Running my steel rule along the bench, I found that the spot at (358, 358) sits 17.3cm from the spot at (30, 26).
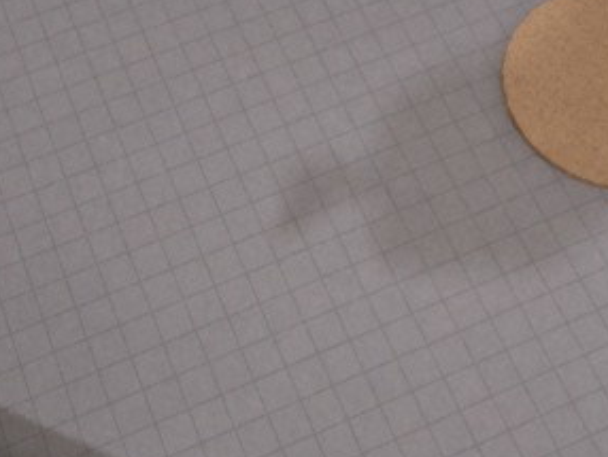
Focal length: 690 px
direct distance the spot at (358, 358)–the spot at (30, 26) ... 17.3cm.
